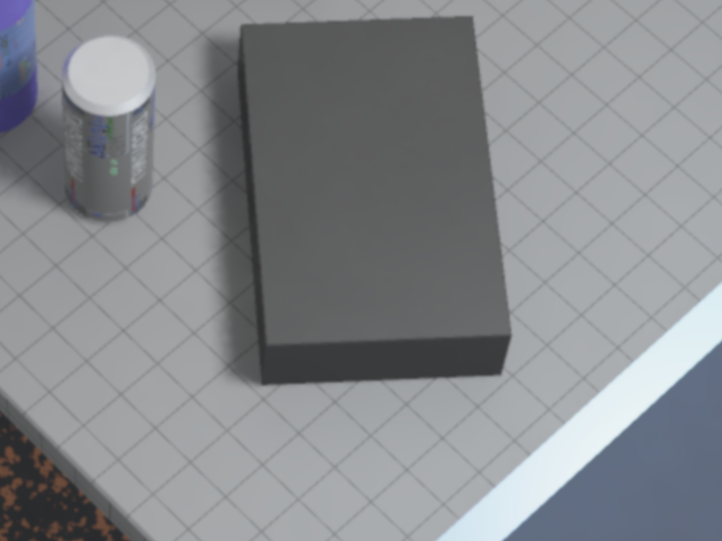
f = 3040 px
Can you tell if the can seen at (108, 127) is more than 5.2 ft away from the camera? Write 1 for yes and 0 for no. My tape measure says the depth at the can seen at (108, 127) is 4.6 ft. 0
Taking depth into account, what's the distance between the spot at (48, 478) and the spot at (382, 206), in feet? about 2.3 ft
